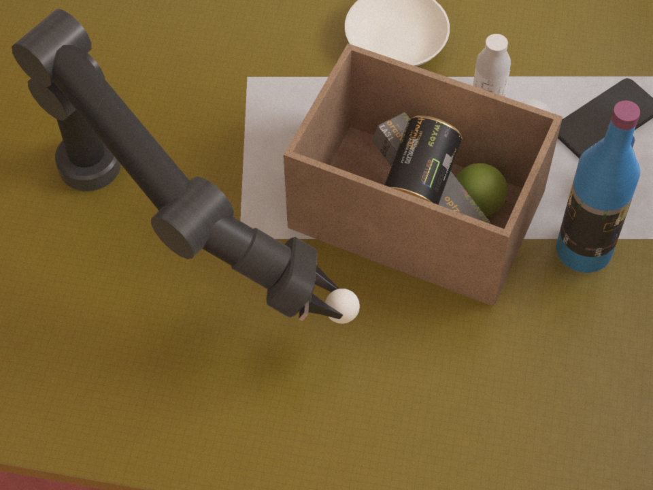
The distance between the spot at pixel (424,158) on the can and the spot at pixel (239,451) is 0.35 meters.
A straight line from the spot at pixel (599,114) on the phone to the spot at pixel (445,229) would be 0.32 meters long.
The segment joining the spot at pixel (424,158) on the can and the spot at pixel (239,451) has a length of 0.35 meters.
